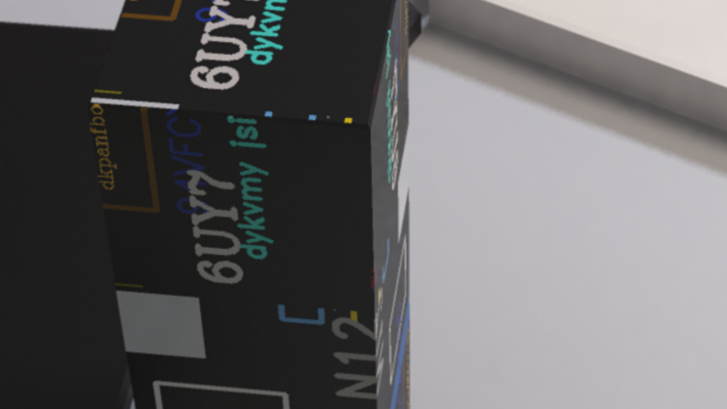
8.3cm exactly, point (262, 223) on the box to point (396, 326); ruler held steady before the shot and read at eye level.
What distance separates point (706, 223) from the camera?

Relative to the camera, point (706, 223) sits at a depth of 60.8cm.

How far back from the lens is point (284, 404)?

Along the camera's viewing axis, point (284, 404) is 46.3cm out.

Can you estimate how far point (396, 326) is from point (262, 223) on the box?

The segment joining point (262, 223) on the box and point (396, 326) has a length of 8.3cm.

